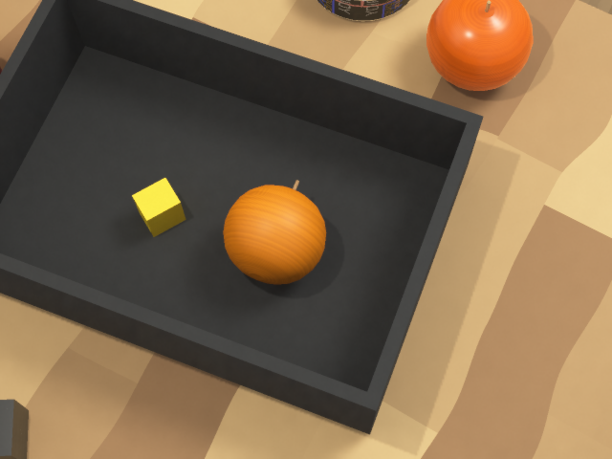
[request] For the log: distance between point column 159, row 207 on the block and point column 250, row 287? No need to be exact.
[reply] 8 centimeters
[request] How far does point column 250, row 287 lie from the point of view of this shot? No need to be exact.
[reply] 68 centimeters
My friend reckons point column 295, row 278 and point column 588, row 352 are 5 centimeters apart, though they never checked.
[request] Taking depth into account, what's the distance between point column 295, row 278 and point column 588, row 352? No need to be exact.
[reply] 20 centimeters
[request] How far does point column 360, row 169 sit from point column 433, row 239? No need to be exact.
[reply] 11 centimeters
